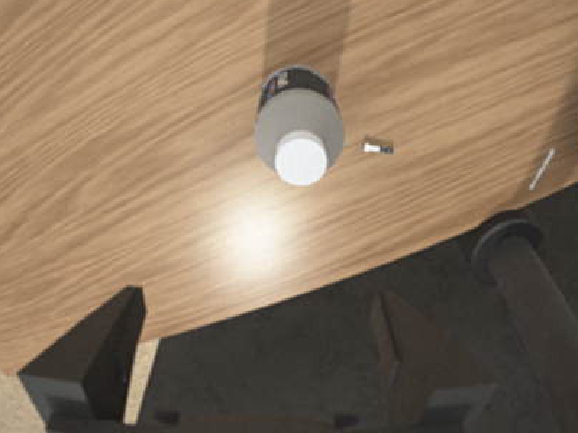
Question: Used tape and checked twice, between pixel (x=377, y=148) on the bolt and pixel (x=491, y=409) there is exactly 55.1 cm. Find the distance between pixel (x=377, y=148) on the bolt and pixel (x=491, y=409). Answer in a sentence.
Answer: The straight-line distance between pixel (x=377, y=148) on the bolt and pixel (x=491, y=409) is 55.1 cm.

